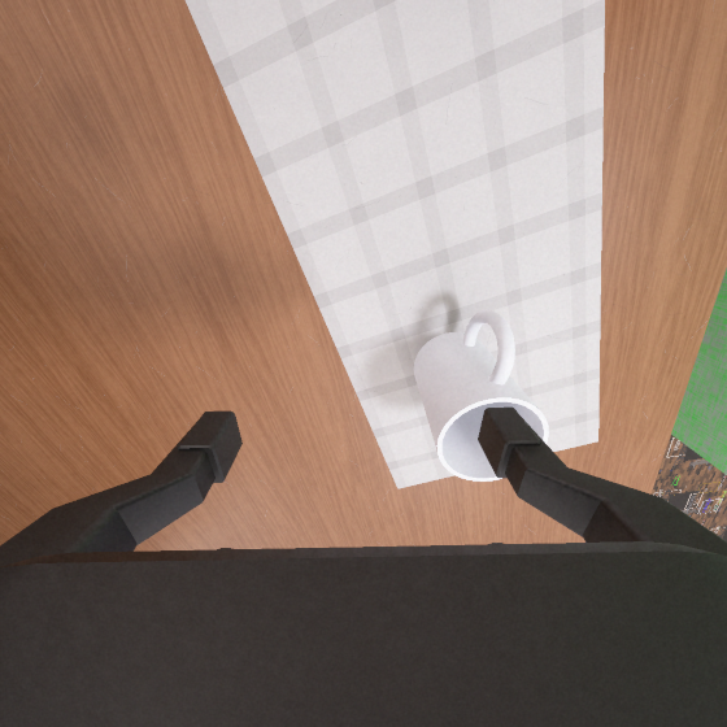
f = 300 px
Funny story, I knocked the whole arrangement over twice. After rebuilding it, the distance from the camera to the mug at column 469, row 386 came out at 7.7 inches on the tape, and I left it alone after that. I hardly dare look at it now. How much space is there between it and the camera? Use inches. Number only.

7.7

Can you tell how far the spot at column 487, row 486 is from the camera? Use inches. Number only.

14.4

